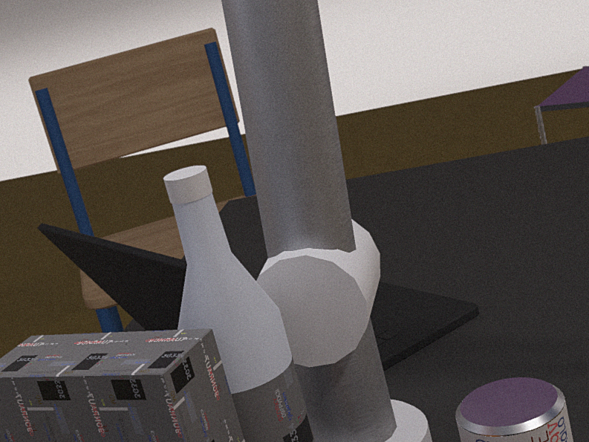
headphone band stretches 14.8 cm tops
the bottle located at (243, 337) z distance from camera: 76.3 cm.
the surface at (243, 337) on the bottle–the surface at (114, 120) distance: 176.7 cm.
